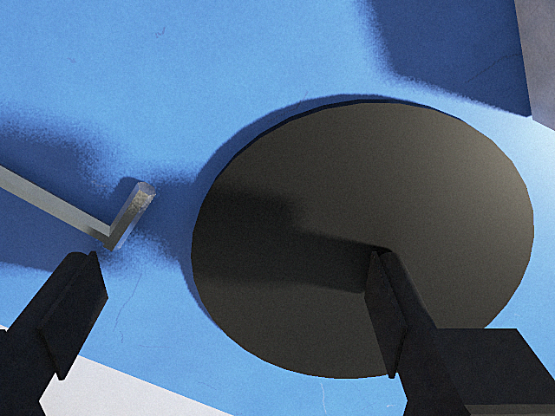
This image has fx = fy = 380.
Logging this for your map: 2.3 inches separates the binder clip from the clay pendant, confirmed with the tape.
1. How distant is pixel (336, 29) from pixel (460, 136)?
Approx. 1.6 inches.
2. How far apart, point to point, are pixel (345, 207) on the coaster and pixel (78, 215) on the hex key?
Approx. 2.9 inches.
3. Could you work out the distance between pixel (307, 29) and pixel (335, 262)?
Approx. 2.5 inches.
